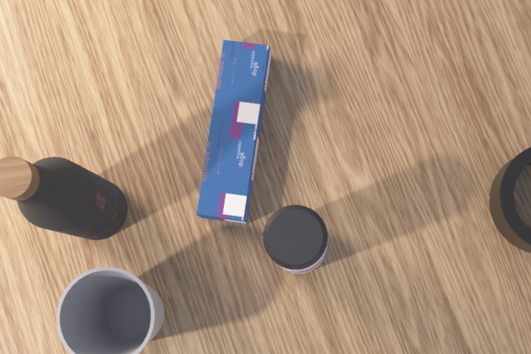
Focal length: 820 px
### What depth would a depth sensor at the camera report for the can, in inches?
That's 26.2 inches.

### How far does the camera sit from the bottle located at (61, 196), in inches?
Depth: 25.3 inches.

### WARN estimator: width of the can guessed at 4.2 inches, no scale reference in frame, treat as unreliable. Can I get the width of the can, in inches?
I'd put it at 2 inches.

